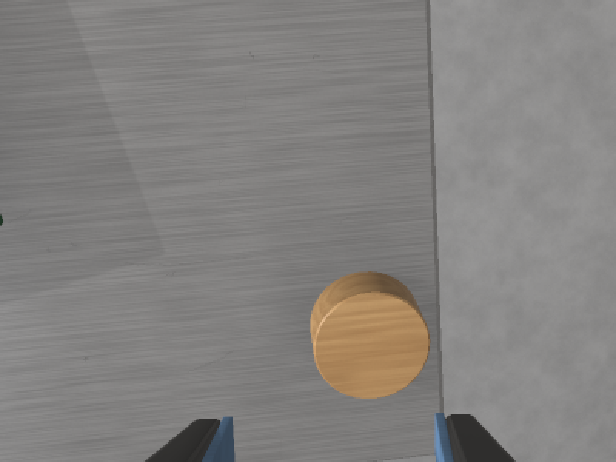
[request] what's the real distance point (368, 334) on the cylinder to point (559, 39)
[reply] About 1039 millimetres
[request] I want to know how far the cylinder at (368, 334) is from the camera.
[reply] About 304 millimetres
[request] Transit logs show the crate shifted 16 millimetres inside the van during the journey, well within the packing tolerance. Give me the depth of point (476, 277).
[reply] About 1335 millimetres
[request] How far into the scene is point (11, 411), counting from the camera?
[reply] About 330 millimetres
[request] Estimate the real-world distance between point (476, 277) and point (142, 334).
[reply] About 1067 millimetres
